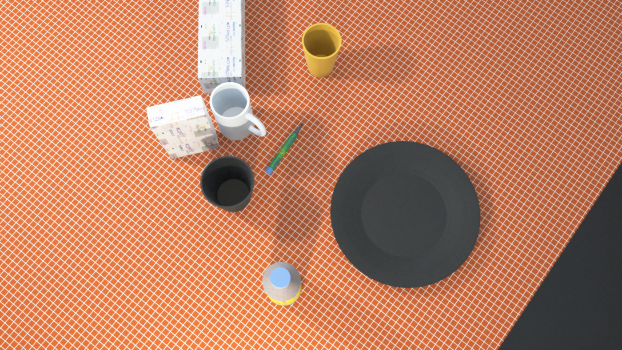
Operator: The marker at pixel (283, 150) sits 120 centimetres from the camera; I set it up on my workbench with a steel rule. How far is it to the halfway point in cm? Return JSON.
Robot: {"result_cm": 60}
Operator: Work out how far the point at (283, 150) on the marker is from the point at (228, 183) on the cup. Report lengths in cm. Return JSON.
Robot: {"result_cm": 11.5}
